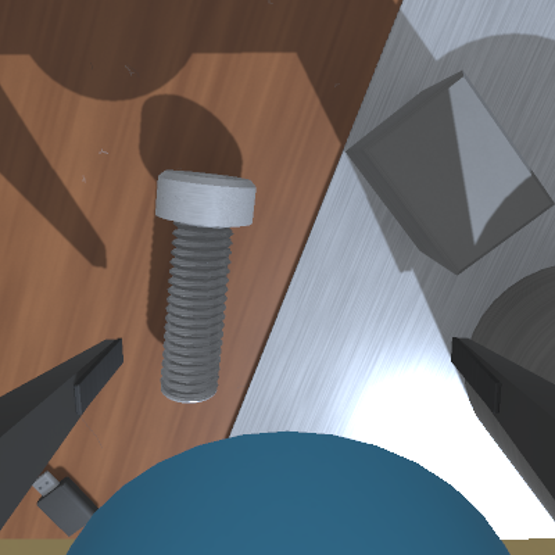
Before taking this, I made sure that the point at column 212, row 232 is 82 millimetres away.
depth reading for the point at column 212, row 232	82 millimetres
